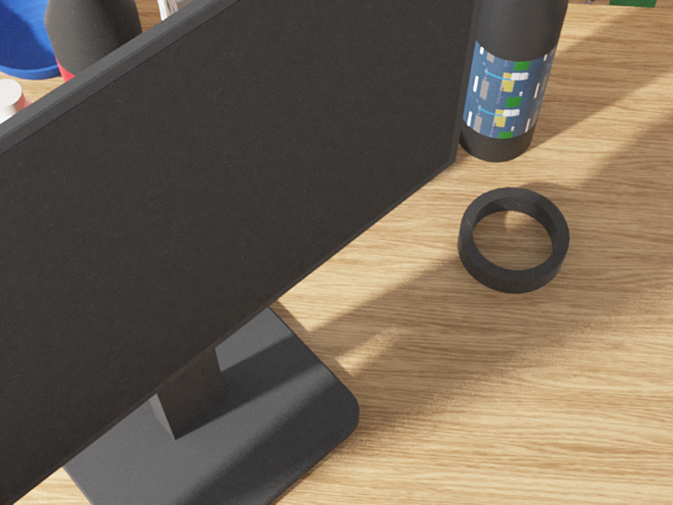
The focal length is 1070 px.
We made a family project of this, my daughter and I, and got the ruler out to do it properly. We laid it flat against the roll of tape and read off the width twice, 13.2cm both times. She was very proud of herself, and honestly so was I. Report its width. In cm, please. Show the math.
Physical size: about 13.2 cm (given)
There's nothing to calculate: the width is 13.2 cm.
